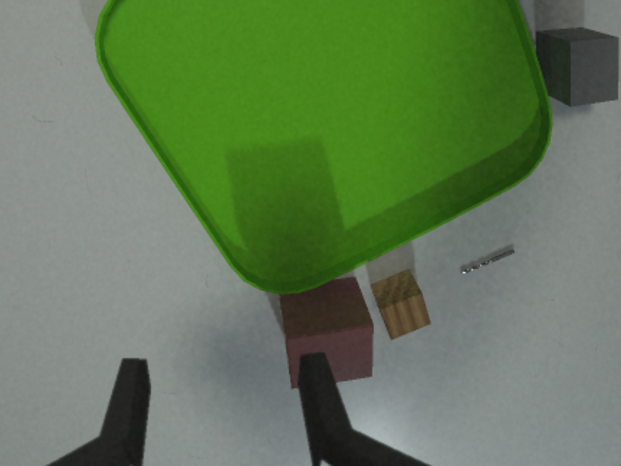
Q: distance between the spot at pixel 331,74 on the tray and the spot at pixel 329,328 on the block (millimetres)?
My estimate is 175 mm.
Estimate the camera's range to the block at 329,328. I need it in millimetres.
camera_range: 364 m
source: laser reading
I think there's been a mix-up: it looks like 364 mm, not 364 m.
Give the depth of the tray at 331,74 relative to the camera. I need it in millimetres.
335 mm.
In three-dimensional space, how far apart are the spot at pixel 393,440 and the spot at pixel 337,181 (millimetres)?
About 316 mm apart.
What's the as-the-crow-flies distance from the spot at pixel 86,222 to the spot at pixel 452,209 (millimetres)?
~279 mm
